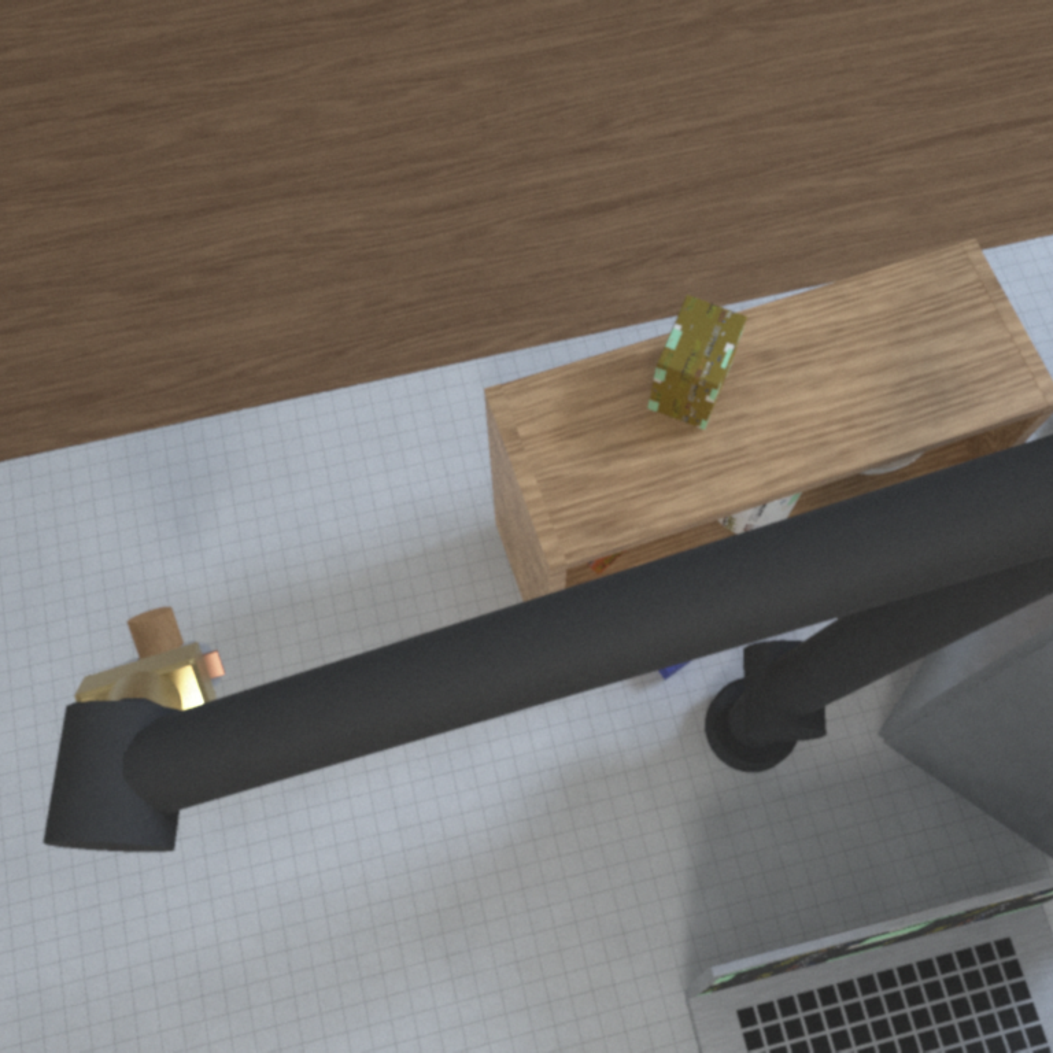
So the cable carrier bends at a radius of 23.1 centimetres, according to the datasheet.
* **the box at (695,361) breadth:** 4.9 centimetres.
